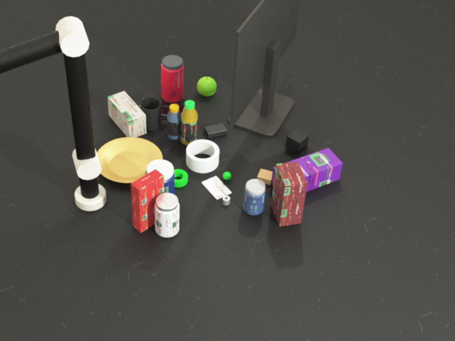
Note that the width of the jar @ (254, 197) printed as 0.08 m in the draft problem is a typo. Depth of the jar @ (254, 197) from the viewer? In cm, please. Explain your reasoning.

Real size ≈ 6.0 cm
Opposite edges: (244, 196), (265, 198)
Size in the image = √((265 − 244)² + (198 − 196)²) = 21 px
Focal length ≈ 760 px
Distance = focal length × real size / size in the image = 760 × 6.0 / 21 = 217.1 cm
